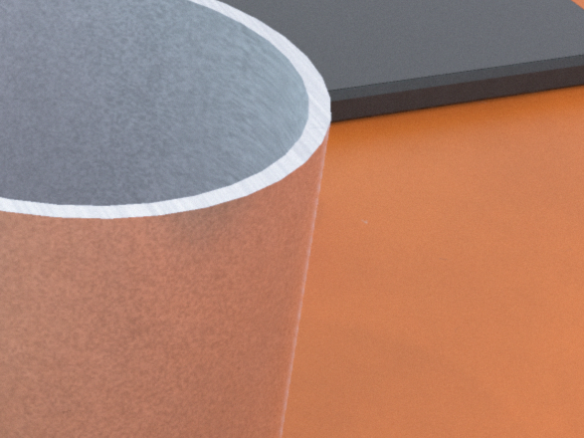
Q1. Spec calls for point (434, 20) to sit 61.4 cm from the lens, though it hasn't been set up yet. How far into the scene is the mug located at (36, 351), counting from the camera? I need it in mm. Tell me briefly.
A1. 276 millimeters.

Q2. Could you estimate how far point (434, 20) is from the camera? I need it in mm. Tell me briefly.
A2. The camera is 522 millimeters from point (434, 20).

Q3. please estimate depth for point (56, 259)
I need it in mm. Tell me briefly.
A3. Close to 269 millimeters.

